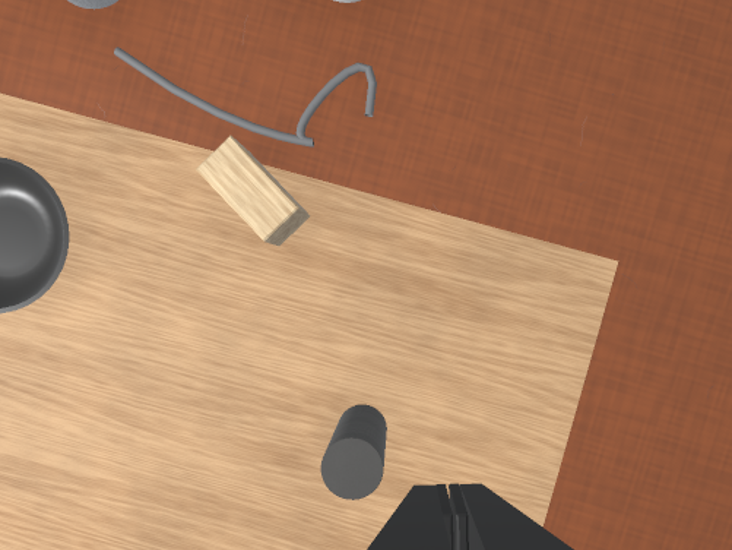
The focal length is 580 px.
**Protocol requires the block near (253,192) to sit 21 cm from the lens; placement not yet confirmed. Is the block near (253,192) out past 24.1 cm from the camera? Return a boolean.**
True

